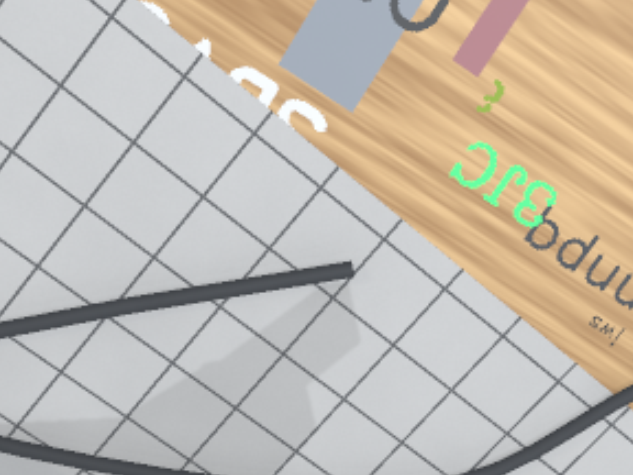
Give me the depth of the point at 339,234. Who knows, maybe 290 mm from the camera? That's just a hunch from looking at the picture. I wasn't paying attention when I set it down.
256 mm.
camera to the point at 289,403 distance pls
270 mm.
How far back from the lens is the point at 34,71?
250 mm.
